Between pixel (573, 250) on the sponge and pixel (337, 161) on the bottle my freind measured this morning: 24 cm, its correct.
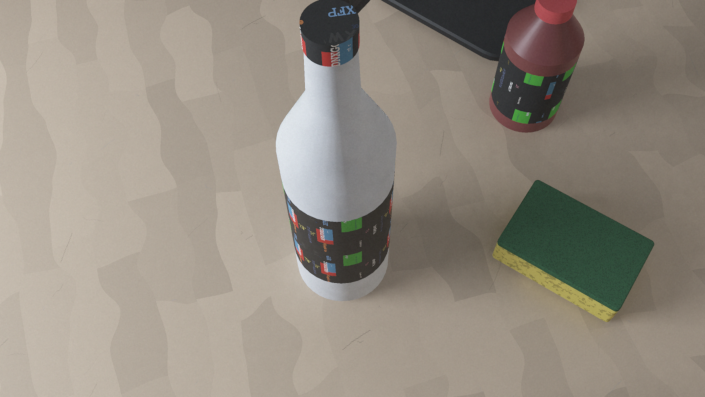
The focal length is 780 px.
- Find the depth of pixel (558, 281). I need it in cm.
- 58.2 cm.
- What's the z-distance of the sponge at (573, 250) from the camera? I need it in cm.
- 58.5 cm.
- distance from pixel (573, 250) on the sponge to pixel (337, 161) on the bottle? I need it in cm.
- 24 cm.
